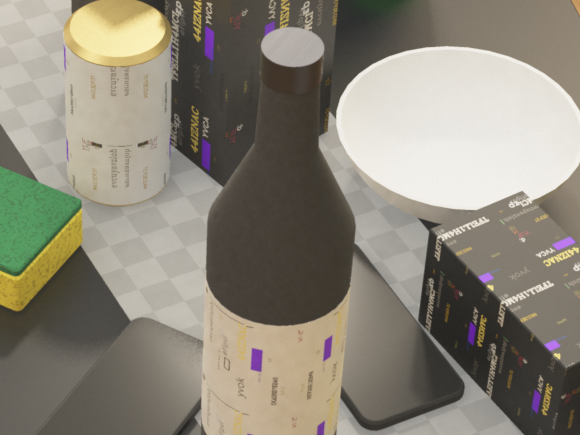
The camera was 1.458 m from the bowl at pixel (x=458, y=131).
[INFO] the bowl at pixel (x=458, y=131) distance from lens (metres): 1.458
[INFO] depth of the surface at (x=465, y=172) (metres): 1.431
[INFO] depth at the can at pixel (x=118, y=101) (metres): 1.332
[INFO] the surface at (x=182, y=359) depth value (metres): 1.291
